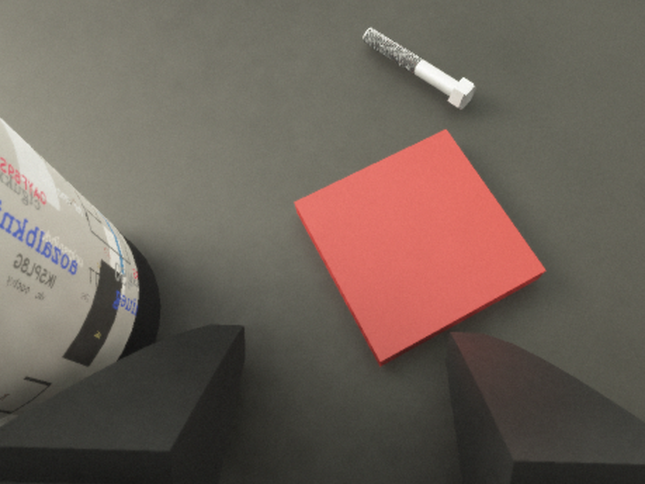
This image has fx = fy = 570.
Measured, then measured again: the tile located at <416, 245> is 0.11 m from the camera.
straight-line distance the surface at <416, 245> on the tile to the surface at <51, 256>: 0.063 m.
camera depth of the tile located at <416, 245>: 0.11 m.
